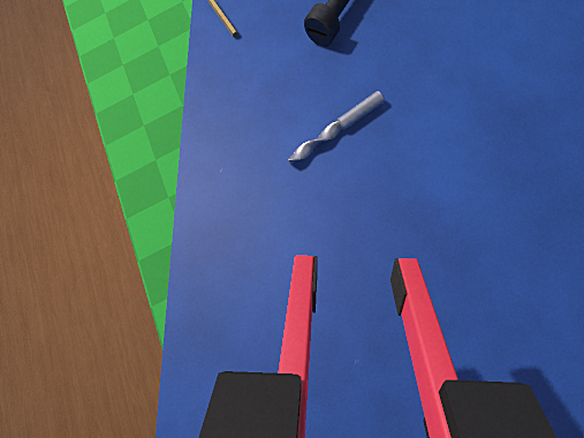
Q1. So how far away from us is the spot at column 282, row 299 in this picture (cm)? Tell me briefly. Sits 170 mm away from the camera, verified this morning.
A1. Based on your figure, 17 cm.

